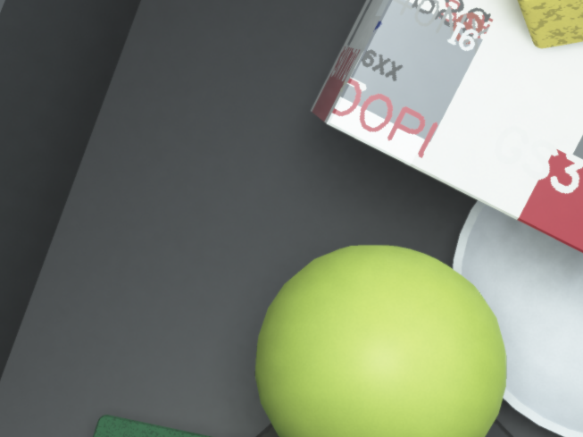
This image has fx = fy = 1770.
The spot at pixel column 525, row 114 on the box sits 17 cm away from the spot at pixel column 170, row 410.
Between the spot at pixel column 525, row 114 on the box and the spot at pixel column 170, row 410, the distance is 17 cm.
